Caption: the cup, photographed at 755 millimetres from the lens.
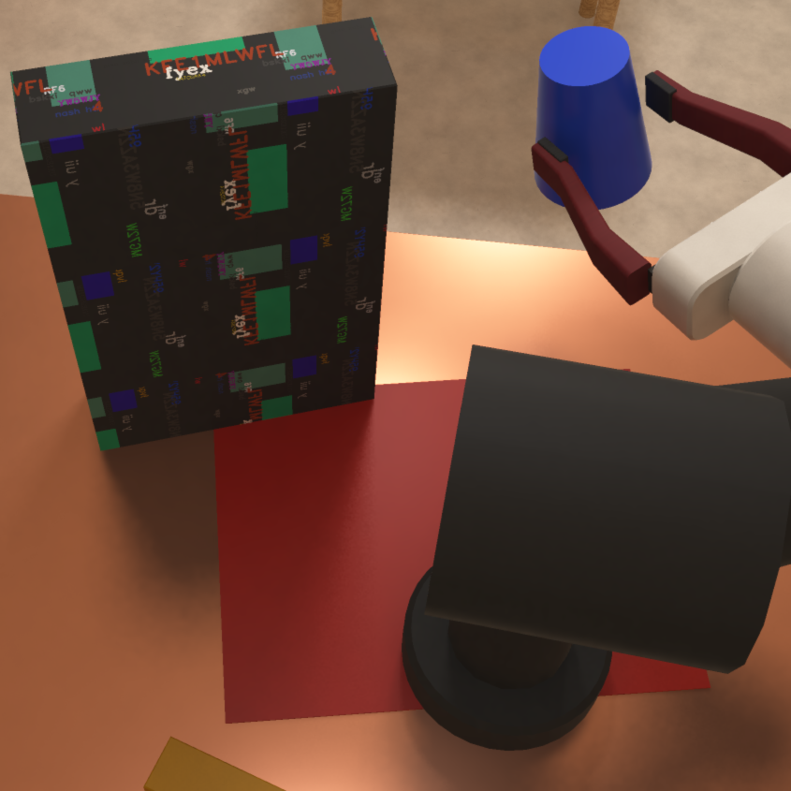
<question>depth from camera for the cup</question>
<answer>755 millimetres</answer>
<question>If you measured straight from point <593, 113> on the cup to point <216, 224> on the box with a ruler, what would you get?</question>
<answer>Approximately 232 millimetres</answer>
